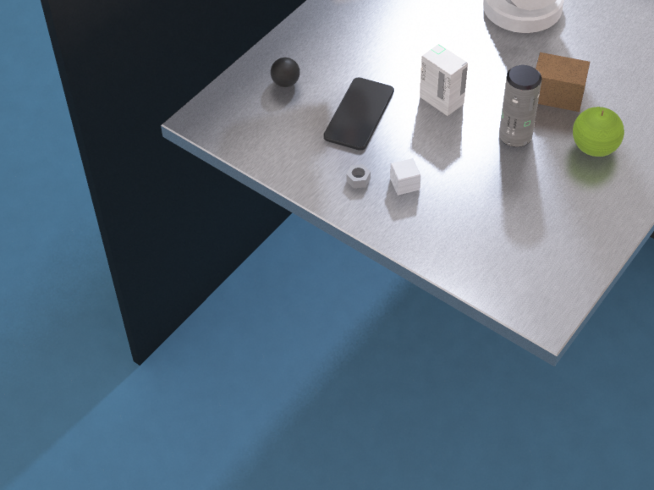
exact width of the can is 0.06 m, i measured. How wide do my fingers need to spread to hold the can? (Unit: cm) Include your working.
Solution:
Physical span = 6.0 cm (given)
There's nothing to calculate: the width is 6.0 cm.
